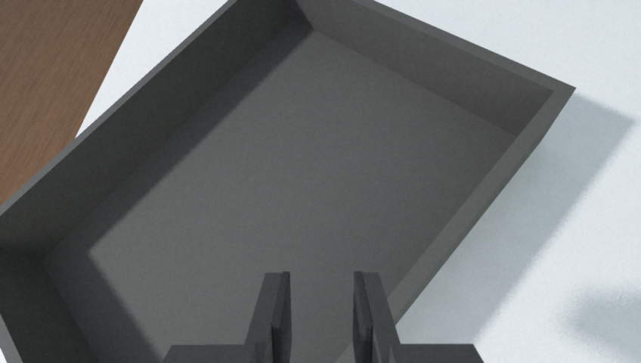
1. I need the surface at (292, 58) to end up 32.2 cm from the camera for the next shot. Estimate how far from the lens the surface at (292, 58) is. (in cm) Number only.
29.9
